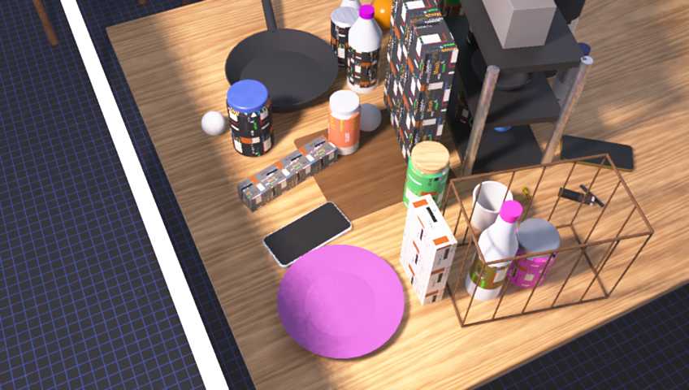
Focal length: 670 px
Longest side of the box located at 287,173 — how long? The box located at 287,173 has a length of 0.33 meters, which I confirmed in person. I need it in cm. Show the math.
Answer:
Real span ≈ 33.0 cm, as given
There's nothing to calculate: the length is 33.0 cm.
